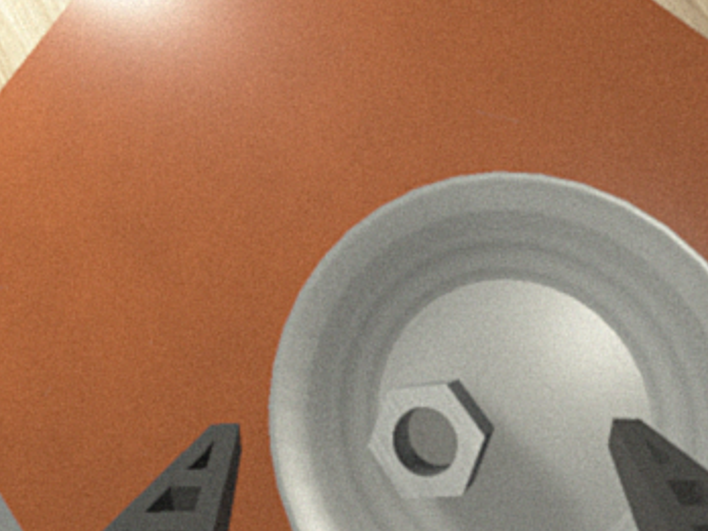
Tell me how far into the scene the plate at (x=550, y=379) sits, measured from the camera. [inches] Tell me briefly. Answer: About 11.1 inches.
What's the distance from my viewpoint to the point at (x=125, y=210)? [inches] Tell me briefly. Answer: About 14.2 inches.
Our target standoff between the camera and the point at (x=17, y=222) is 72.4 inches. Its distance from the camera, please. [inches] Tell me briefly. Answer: Around 15.1 inches.
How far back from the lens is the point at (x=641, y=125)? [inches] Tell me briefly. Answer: Roughly 10.9 inches from the viewpoint.
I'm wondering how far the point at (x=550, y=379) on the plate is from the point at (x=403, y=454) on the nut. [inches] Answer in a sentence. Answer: That's roughly 2.4 inches.
